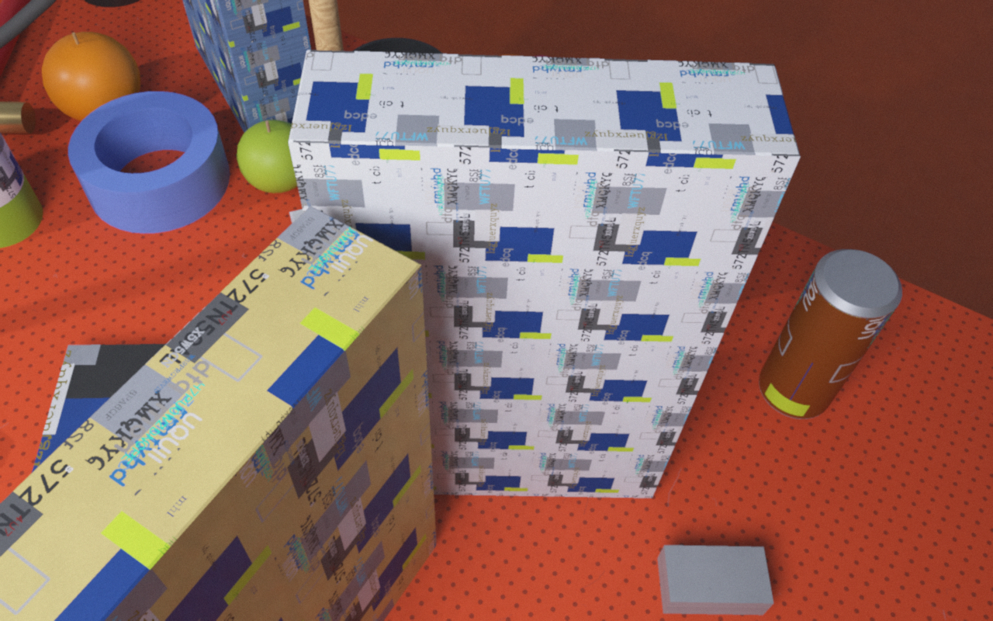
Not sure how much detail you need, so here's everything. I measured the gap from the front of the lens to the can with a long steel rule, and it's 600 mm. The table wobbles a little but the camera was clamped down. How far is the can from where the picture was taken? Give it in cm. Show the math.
Depth ≈ 60.0 cm (from the question)
There's nothing to calculate: the depth is 60.0 cm.
